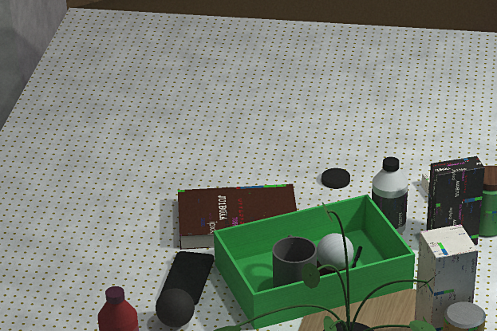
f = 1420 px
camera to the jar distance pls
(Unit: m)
2.57 metres
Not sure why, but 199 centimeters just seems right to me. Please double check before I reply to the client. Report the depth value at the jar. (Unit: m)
2.57 metres
